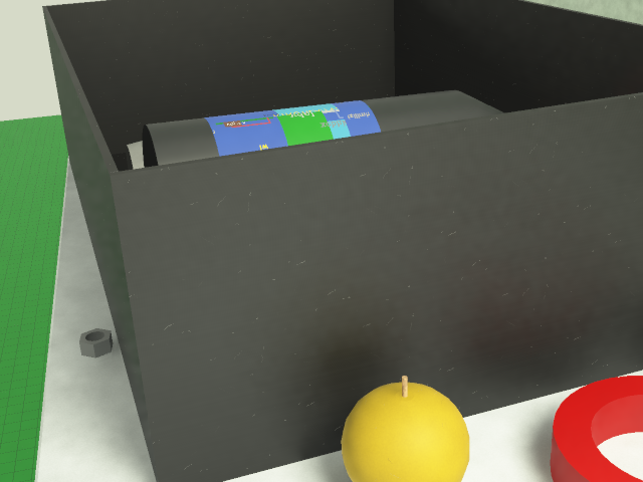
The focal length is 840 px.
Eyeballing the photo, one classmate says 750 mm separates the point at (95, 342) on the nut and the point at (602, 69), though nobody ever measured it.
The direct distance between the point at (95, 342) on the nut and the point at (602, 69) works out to 431 mm.
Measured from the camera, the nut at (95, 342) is 546 mm away.
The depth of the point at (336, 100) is 1019 mm.
